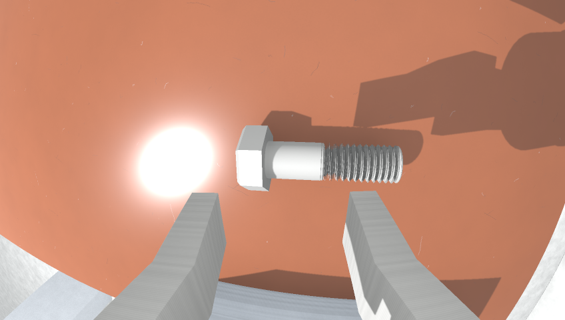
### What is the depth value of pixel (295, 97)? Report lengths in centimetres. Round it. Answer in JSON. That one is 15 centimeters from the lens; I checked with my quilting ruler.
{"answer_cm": 15}

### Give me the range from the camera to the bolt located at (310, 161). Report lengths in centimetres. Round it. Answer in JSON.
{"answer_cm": 13}

